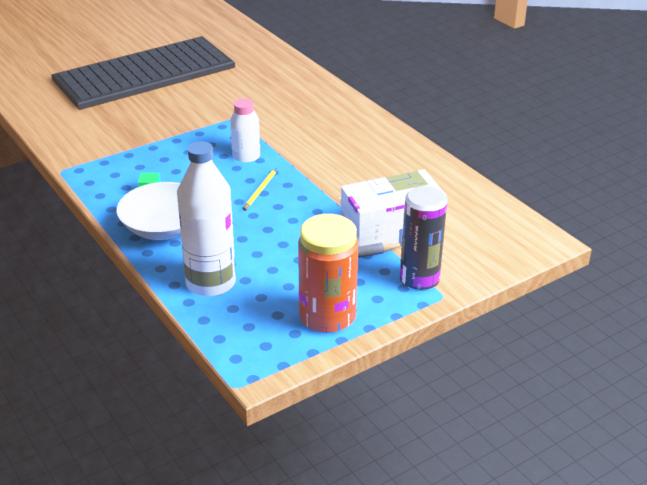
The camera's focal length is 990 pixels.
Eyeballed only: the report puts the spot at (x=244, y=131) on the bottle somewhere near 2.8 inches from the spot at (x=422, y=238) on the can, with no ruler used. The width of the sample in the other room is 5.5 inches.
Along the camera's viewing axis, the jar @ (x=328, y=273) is 46 inches out.
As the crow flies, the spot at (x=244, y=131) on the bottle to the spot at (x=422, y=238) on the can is 15.9 inches.
